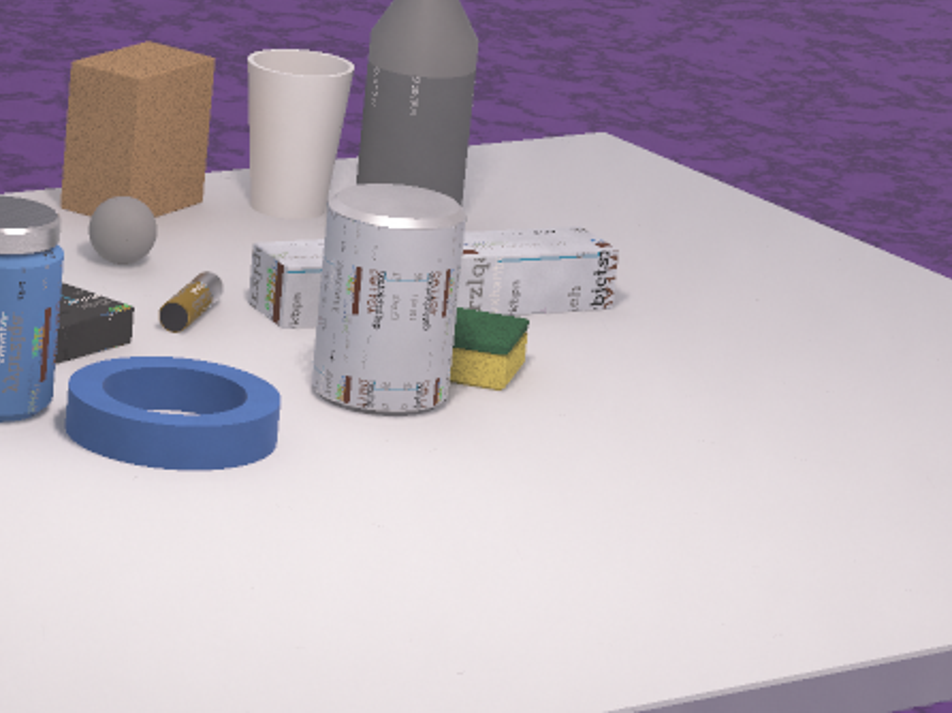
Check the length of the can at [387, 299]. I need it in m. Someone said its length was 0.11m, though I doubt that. 0.12m, roughly.
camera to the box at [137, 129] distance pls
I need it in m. Around 2.69m.
